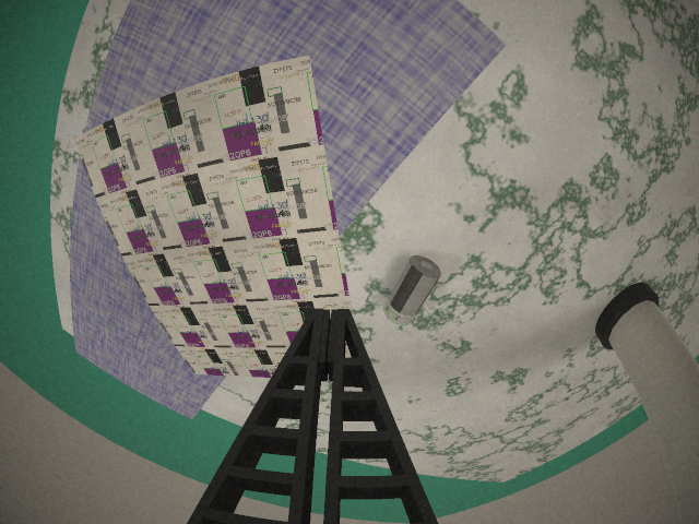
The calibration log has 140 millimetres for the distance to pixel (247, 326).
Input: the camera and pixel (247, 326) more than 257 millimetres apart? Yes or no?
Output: No.
